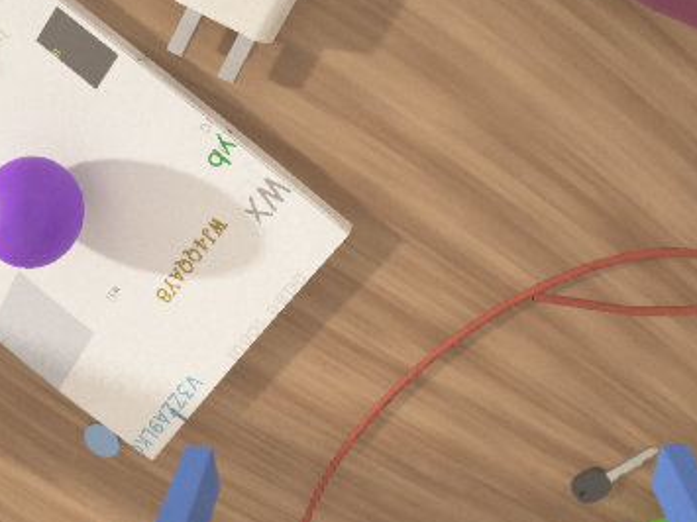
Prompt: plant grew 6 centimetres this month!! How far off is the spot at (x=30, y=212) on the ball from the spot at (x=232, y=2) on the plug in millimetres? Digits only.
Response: 100

